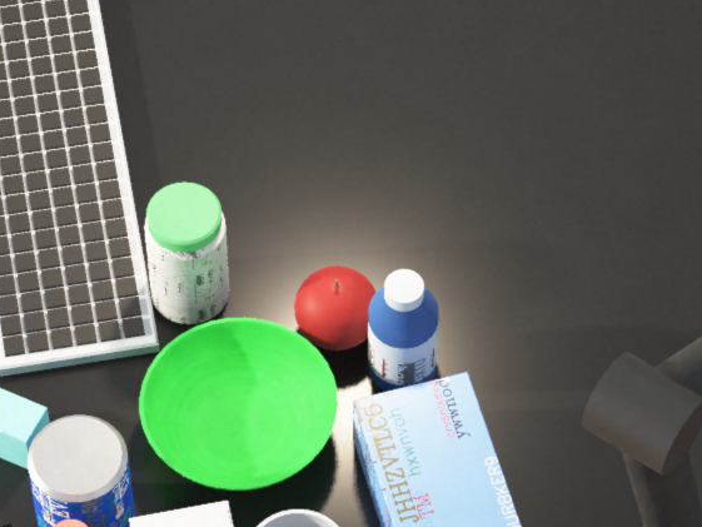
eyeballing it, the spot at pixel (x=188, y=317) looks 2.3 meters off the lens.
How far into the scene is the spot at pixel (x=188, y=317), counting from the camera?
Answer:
2.64 meters
